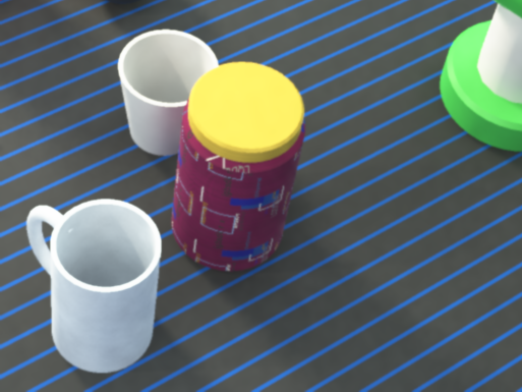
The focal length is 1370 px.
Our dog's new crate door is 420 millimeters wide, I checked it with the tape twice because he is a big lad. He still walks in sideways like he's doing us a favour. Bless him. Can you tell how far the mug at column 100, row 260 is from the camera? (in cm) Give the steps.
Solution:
Actual span: about 7.1 cm
Edge pixels: (51, 291), (157, 280)
Apparent span = sqrt((157 - 51)^2 + (291 - 280)^2) = 107 px
Depth = focal length * actual span / apparent span = 1370 * 7.1 / 107 = 90.9 cm
